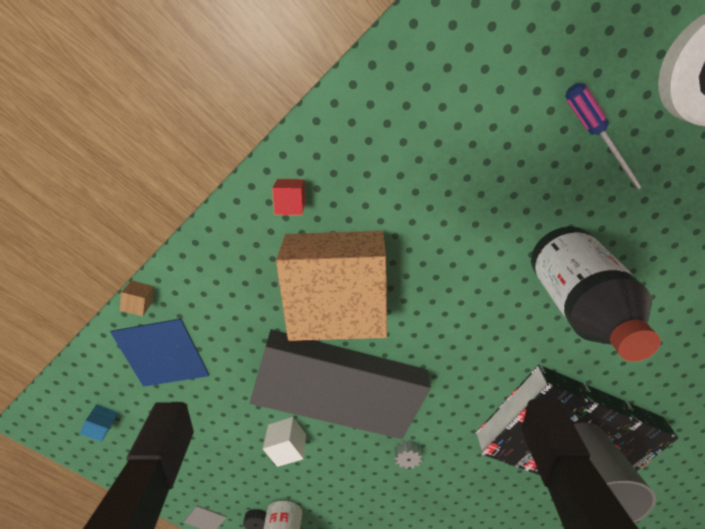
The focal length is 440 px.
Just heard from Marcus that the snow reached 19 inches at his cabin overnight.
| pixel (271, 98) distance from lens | 40 inches |
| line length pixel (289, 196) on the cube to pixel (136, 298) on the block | 8 inches |
